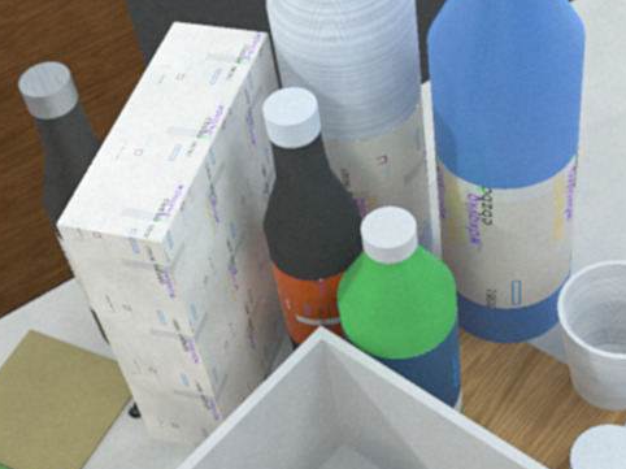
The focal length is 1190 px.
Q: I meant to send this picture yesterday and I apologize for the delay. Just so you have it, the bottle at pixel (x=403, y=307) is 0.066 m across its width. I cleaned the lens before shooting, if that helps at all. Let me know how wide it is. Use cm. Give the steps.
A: Physical size = 6.6 cm (from the question)
There's nothing to calculate: the width is 6.6 cm.
